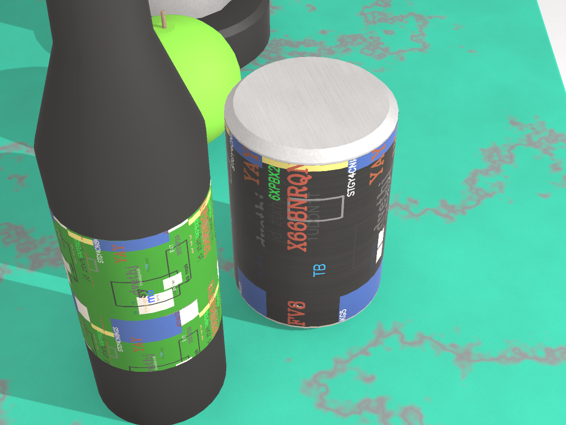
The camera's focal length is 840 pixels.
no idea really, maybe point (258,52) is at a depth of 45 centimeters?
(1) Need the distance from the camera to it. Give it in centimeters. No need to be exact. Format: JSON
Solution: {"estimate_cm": 57}
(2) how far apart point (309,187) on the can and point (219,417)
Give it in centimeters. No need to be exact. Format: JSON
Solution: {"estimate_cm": 11}
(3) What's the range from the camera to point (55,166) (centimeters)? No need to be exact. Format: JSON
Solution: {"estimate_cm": 28}
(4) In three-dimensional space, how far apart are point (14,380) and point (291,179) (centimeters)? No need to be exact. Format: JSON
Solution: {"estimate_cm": 16}
